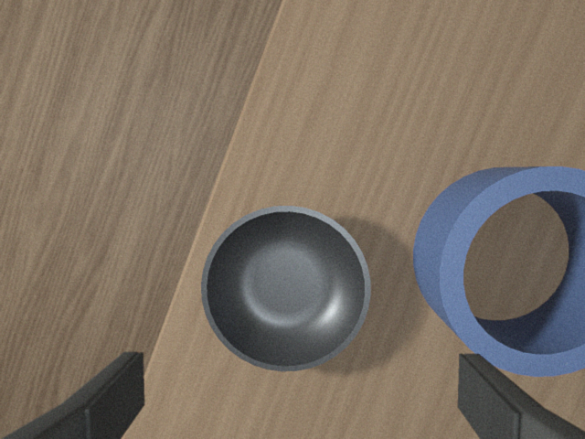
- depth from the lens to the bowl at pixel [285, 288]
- 25.3 cm
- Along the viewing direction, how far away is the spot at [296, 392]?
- 26.4 cm
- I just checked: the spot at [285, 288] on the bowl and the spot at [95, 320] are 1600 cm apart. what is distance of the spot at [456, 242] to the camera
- 20.4 cm
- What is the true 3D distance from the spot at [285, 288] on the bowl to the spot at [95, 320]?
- That 1600 cm doesn't fit this picture. I'd estimate 88.7 cm.
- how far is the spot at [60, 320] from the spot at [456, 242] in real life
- 101.7 cm
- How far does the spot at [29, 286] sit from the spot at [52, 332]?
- 11.3 cm
